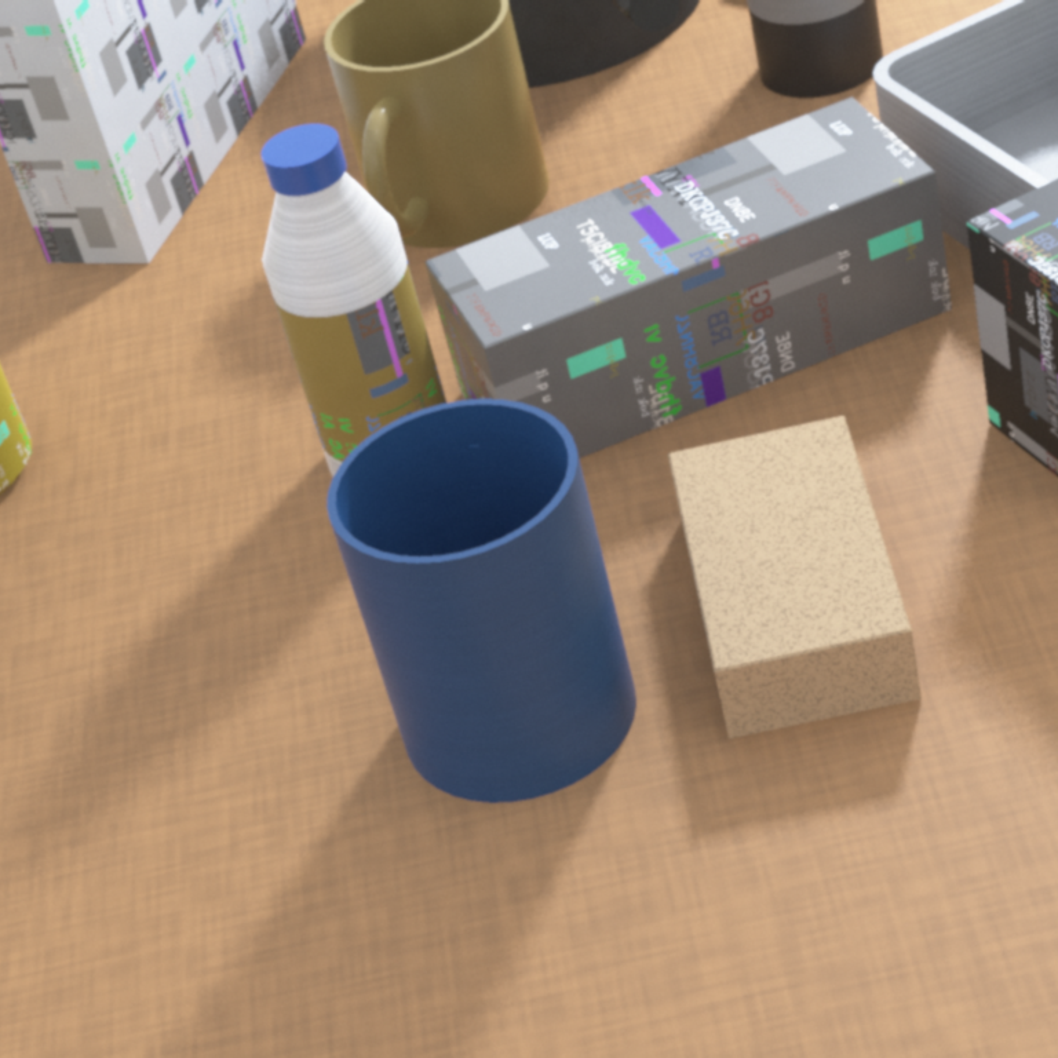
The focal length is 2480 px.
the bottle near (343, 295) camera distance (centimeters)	94.8
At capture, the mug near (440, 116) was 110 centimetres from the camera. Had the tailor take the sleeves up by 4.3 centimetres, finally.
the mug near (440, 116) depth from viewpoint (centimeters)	110
